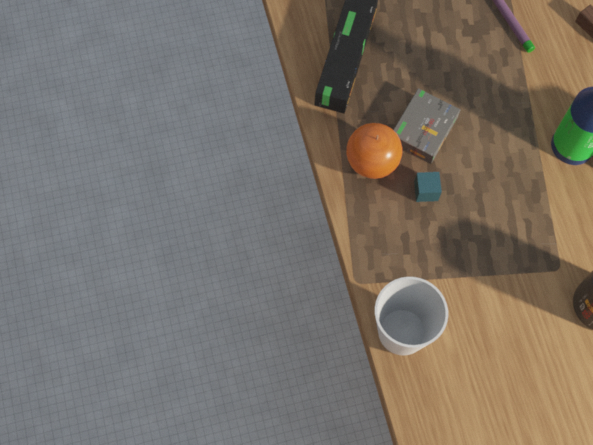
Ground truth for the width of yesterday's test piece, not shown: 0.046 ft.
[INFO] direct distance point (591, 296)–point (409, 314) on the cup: 0.8 ft
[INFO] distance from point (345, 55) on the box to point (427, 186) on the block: 0.8 ft
